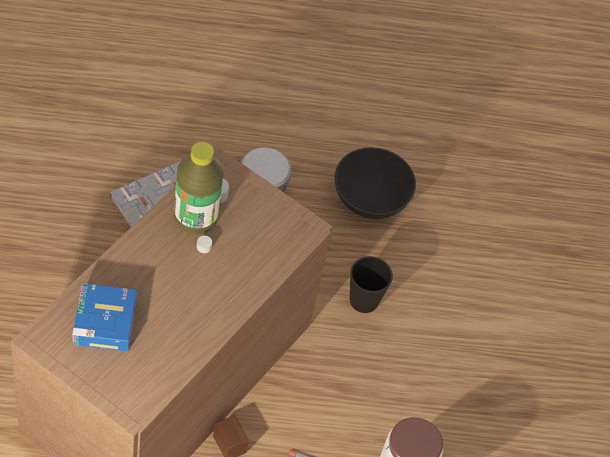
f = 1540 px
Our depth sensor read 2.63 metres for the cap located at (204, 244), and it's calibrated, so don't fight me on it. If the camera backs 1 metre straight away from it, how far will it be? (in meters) 3.63 metres
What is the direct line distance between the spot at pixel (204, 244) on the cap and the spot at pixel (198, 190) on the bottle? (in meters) 0.12 metres
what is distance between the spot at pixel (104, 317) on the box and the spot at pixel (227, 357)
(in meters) 0.23 metres
